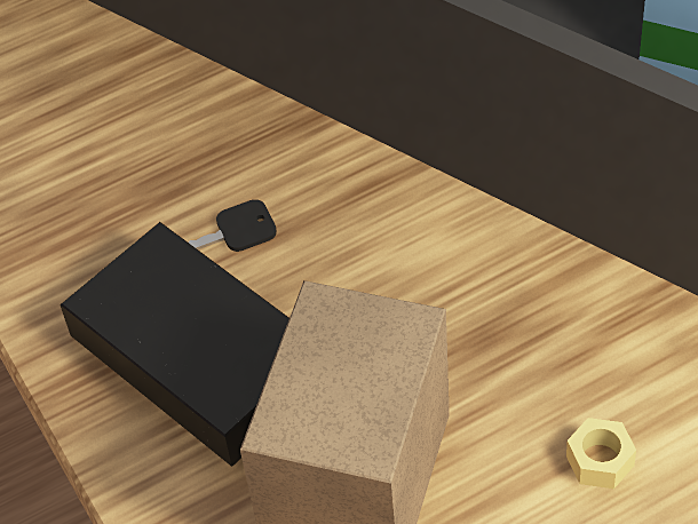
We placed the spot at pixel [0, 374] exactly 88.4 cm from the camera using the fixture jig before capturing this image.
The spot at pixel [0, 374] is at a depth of 88.4 cm.
